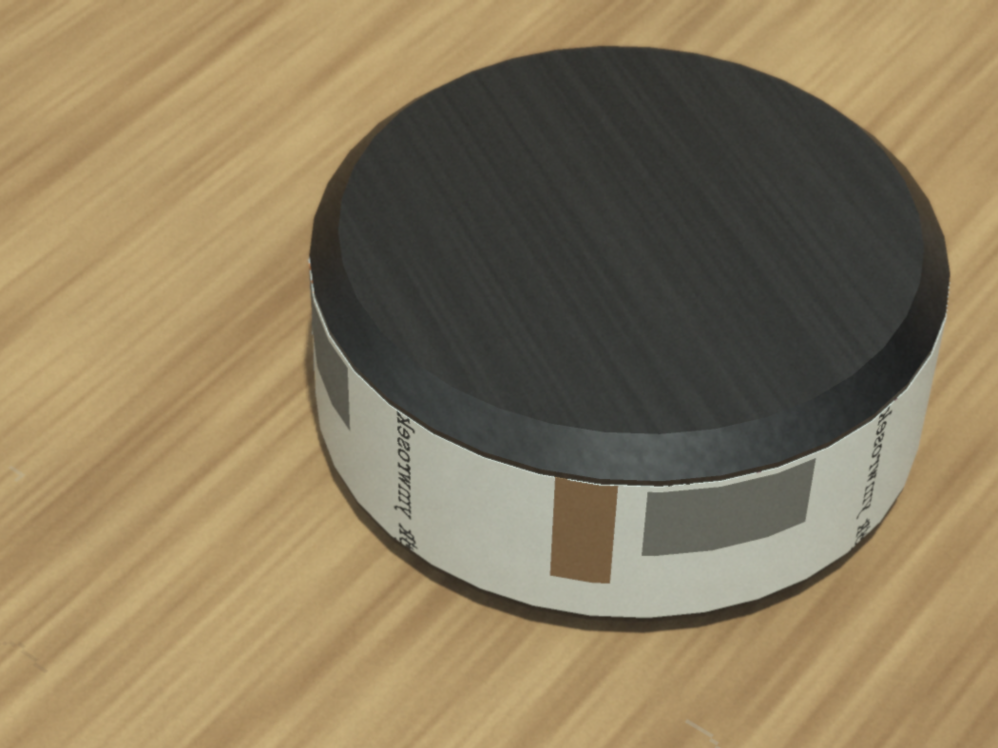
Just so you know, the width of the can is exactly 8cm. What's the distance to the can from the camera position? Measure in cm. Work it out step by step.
Actual size ≈ 8.0 cm (as stated)
Opposite edges: (313, 333), (942, 333)
Apparent size = 942 − 313 = 629 px
Focal length ≈ 2340 px
Distance = focal length × actual size ÷ apparent size = 2340 × 8.0 ÷ 629 = 29.8 cm
